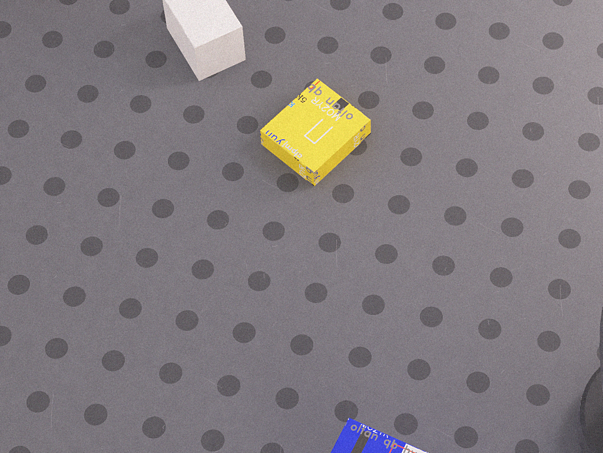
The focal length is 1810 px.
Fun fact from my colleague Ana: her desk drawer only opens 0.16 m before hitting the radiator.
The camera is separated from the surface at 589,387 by 1.7 m.
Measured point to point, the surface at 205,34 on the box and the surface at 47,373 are 0.4 m apart.
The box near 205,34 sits 1.8 m from the camera.
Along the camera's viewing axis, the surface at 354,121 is 1.8 m out.
